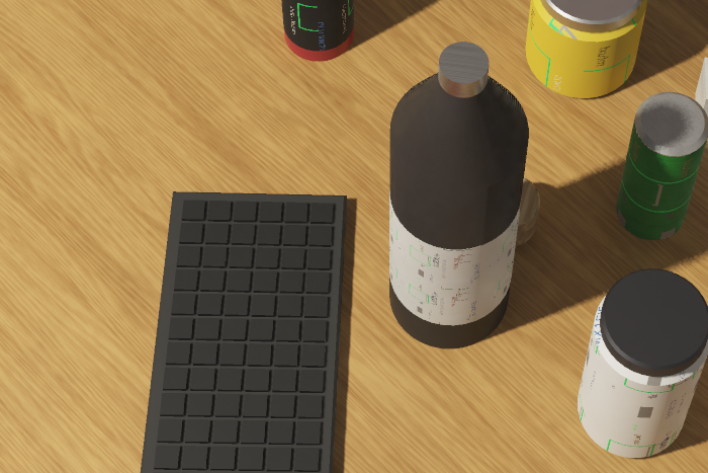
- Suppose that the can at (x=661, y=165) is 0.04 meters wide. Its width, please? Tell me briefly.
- The physical width of the can at (x=661, y=165) comes out to 0.04 meters.
